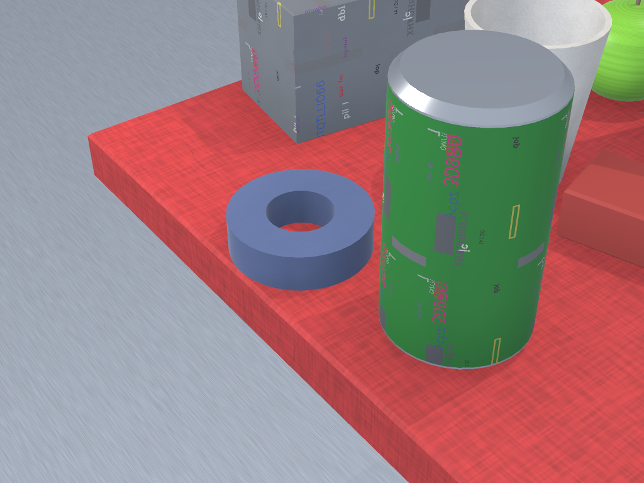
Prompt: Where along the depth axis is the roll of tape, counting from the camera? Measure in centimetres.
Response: Roughly 43.5 cm from the viewpoint.

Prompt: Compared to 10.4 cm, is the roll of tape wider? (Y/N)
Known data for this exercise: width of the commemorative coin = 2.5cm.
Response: N

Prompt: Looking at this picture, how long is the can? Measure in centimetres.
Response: That's around 13.3 cm.

